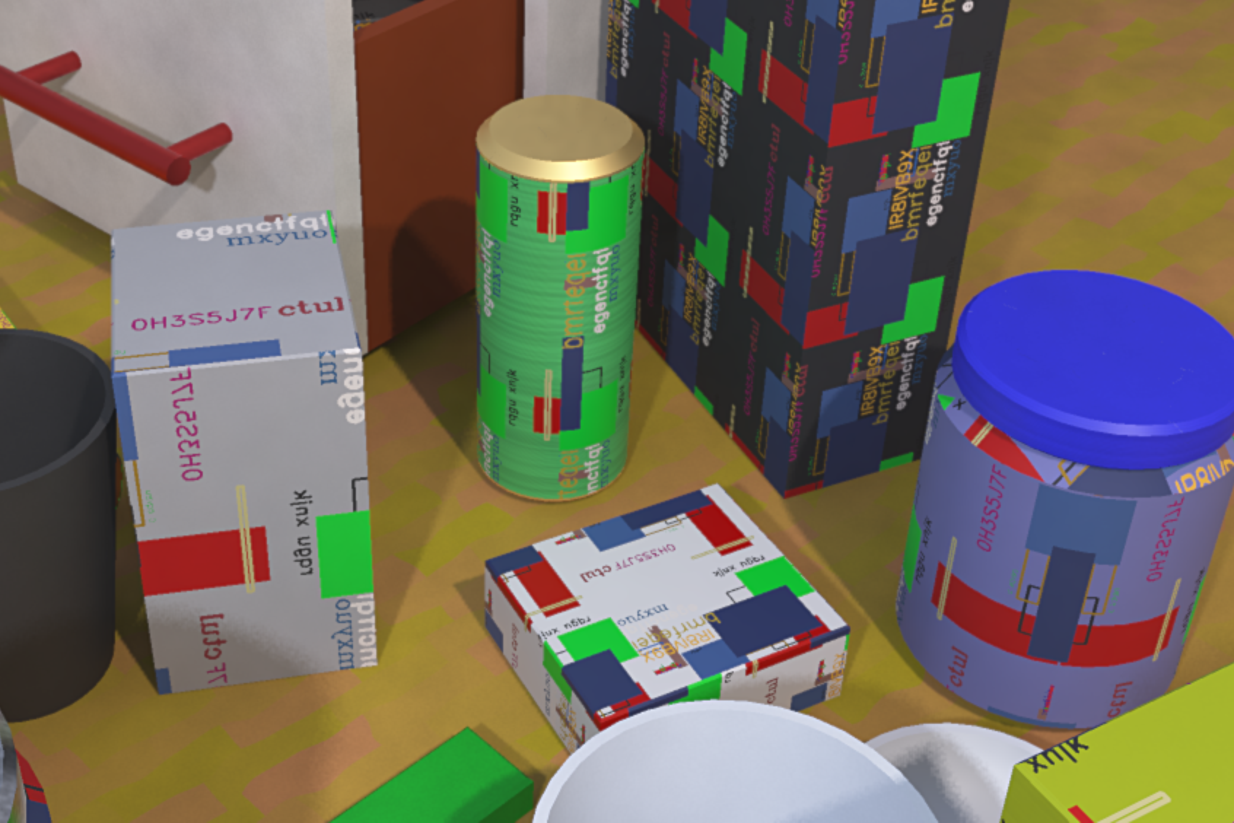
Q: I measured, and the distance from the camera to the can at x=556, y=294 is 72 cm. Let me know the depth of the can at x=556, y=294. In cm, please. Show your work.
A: Distance ≈ 72.0 cm (from the question)
There's nothing to calculate: the depth is 72.0 cm.
